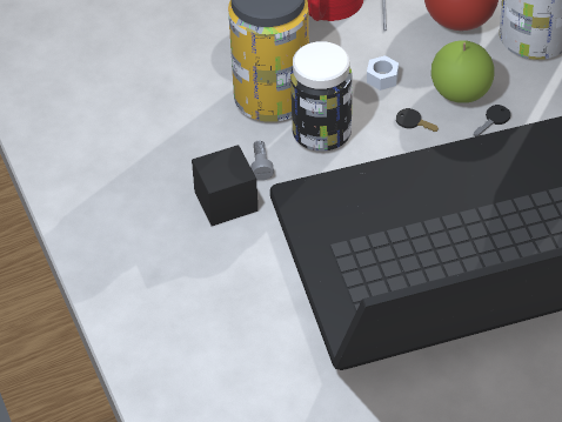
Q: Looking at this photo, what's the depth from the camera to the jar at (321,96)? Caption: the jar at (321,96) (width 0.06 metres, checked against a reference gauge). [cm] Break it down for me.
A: Real span ≈ 6.0 cm (given)
Edges: (292, 96), (350, 96)
Span in the image = 350 − 292 = 58 px
Focal length ≈ 1640 px
Depth = focal length × real span / span in the image = 1640 × 6.0 / 58 = 169.7 cm
